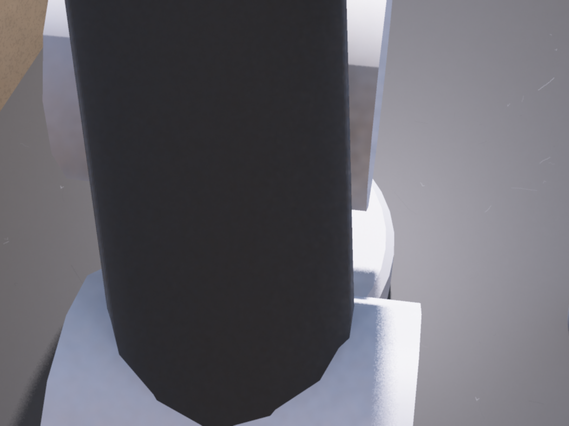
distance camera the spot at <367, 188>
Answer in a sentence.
The spot at <367, 188> is at a depth of 381 mm.
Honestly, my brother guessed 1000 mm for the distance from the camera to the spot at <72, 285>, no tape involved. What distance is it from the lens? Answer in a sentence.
The z-distance from the camera to the spot at <72, 285> is 533 mm.
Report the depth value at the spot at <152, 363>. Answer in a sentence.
The z-distance from the camera to the spot at <152, 363> is 324 mm.
